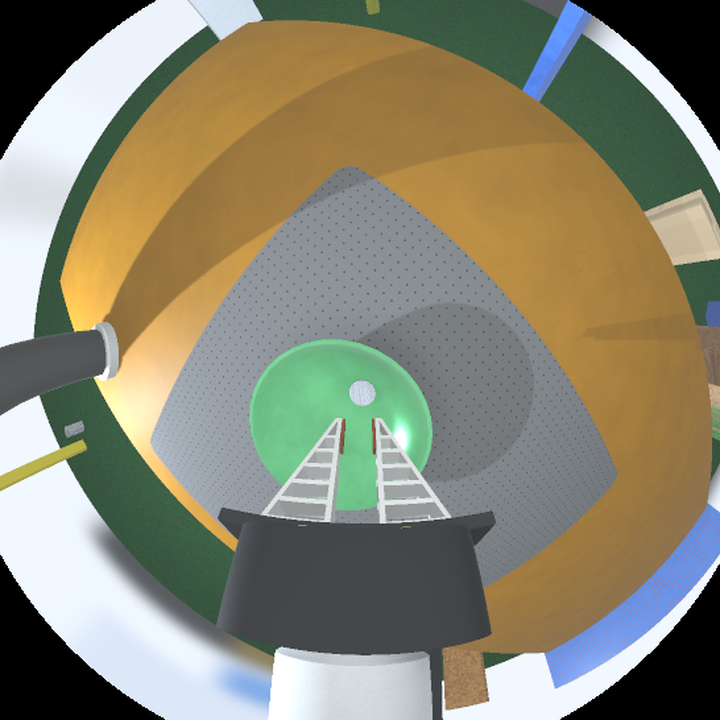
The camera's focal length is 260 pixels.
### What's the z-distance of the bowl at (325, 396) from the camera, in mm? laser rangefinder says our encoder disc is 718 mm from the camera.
About 218 mm.

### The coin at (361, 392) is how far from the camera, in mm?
I'd say 208 mm.

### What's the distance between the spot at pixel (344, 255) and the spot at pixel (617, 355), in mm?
Approximately 303 mm.

